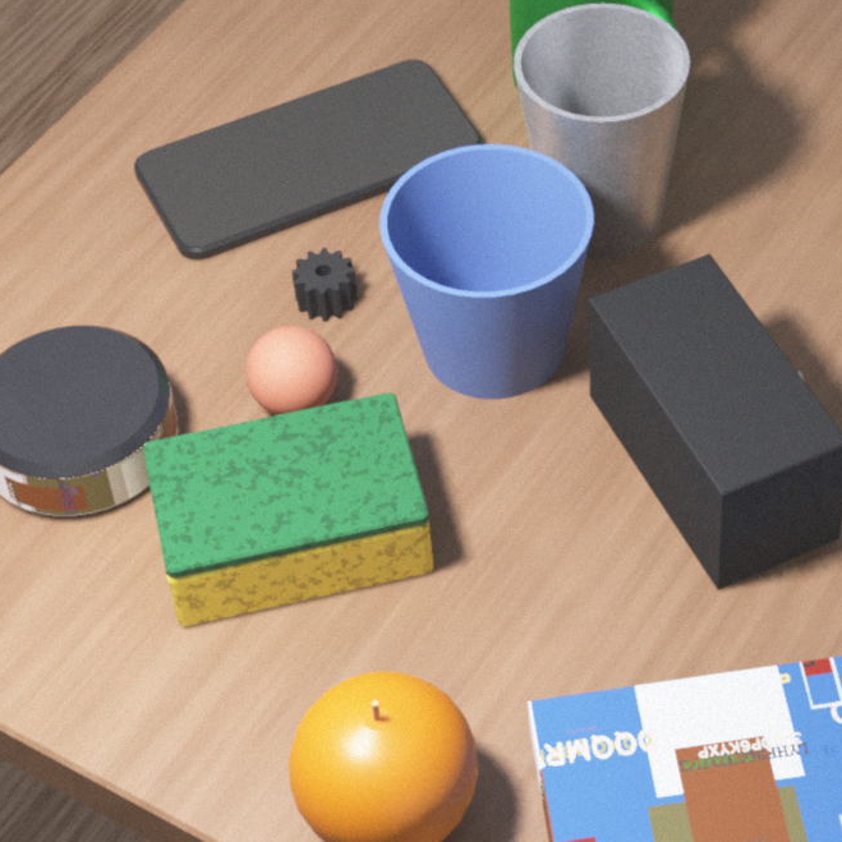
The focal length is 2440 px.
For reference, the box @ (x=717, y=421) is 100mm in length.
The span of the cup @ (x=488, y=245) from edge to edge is 62mm.
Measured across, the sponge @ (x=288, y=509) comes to 78mm.
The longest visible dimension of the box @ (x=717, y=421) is 100mm.
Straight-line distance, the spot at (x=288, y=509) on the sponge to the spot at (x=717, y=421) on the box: 131mm.
